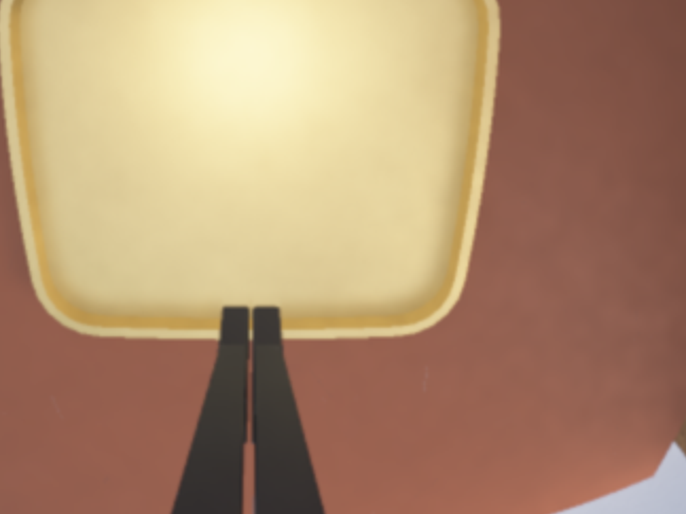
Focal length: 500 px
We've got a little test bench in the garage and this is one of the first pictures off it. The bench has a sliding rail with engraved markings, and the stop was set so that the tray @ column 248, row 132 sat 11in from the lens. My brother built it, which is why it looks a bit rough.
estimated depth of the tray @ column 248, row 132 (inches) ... 11
